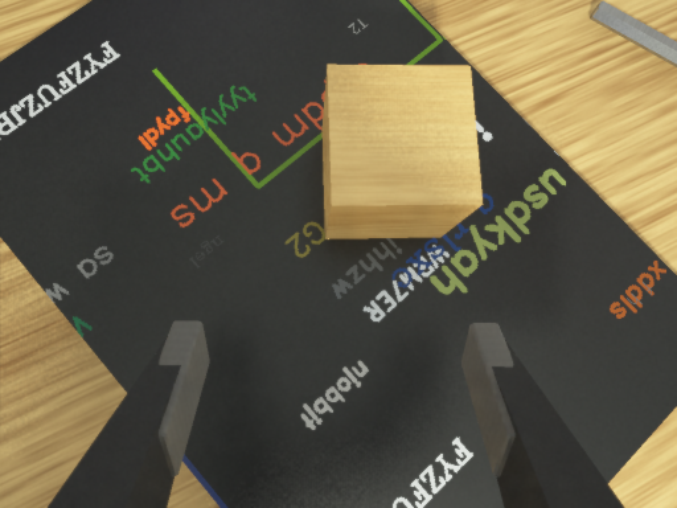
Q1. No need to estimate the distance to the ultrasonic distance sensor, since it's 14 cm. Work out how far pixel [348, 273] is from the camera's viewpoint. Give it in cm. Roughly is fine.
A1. 17 cm

